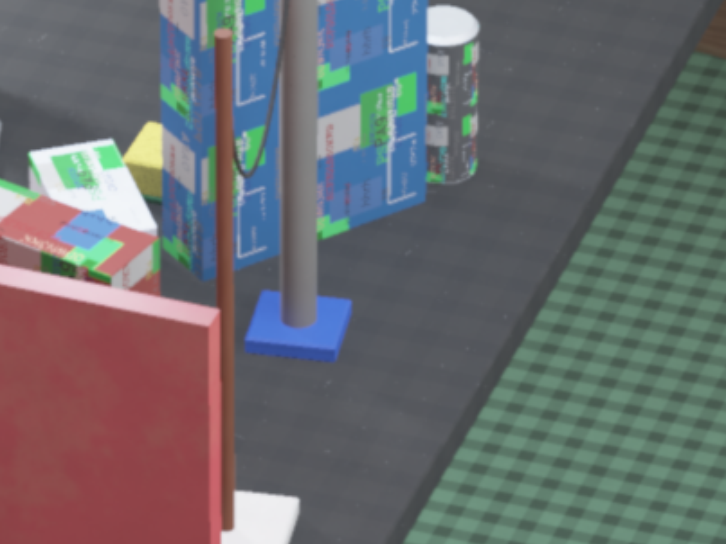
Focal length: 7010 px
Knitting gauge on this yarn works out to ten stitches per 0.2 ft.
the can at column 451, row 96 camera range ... 17.5 ft
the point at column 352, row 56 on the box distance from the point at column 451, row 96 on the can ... 0.4 ft
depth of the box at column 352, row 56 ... 17.2 ft
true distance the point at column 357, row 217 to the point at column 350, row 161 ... 0.2 ft
